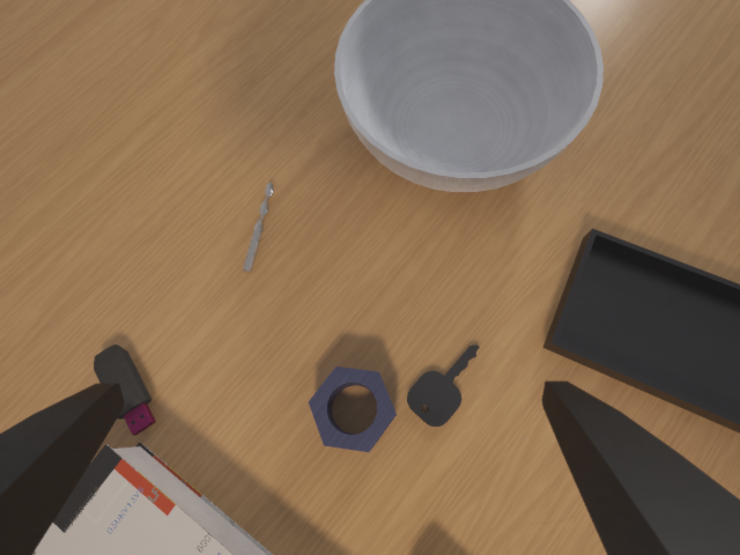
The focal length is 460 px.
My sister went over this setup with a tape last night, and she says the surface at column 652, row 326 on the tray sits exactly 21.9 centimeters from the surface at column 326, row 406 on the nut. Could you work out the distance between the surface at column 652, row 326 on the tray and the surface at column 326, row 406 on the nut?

21.9 centimeters.

